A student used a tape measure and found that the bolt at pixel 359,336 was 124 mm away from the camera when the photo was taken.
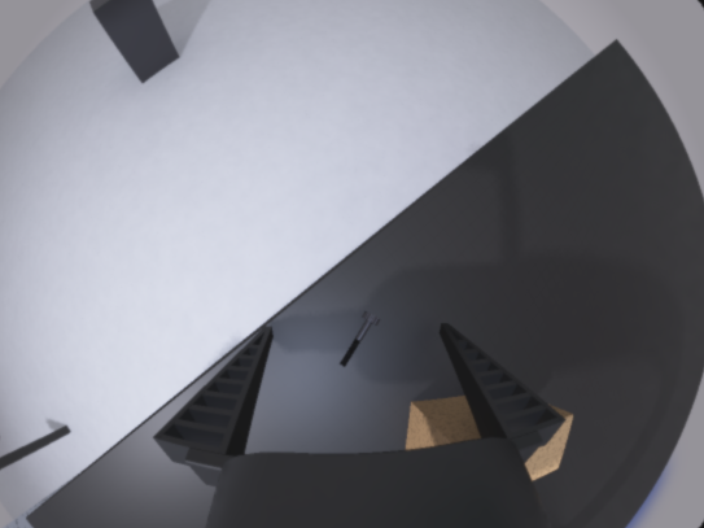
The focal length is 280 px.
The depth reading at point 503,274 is 145 mm.
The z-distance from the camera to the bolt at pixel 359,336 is 124 mm.
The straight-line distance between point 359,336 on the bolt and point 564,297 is 145 mm.
